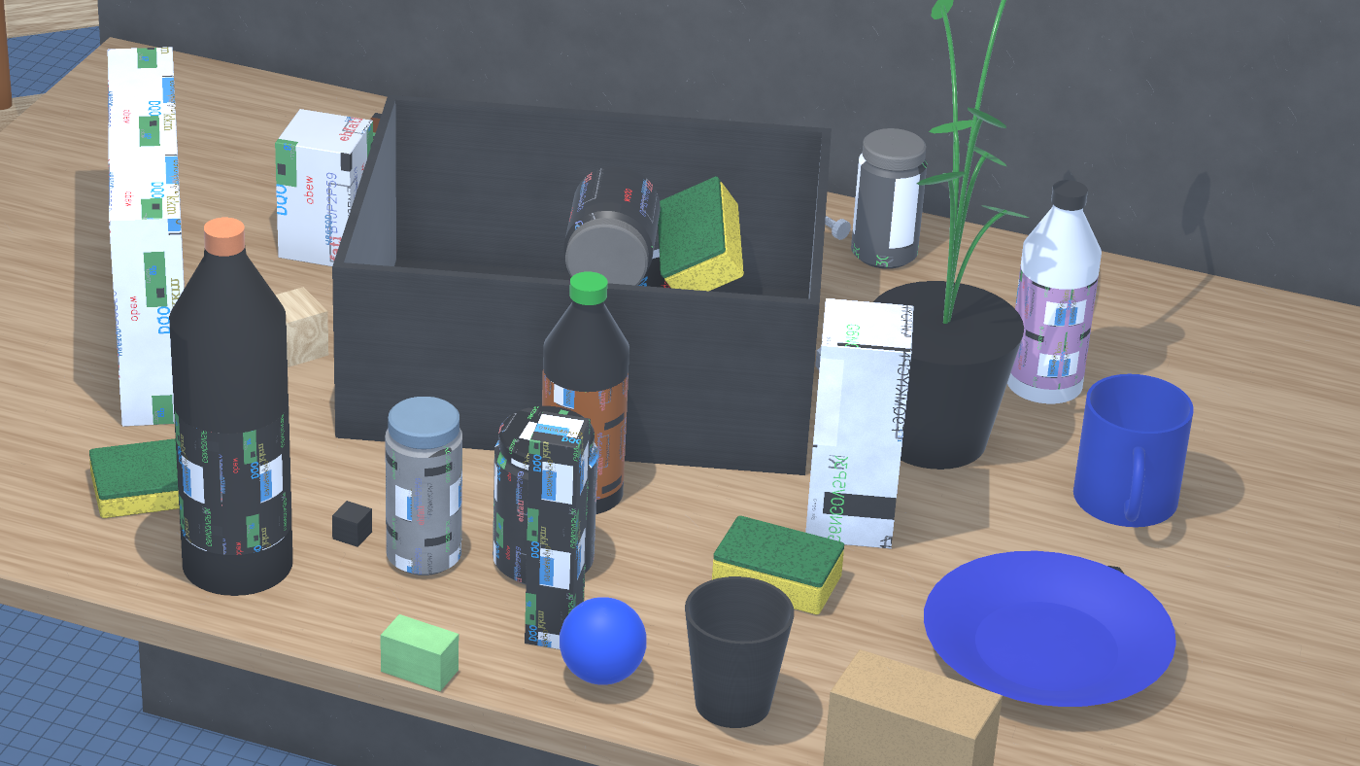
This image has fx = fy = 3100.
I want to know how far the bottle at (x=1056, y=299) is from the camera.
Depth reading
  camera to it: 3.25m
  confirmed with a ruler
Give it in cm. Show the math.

Distance ≈ 325.0 cm (given)
There's nothing to calculate: the depth is 325.0 cm.
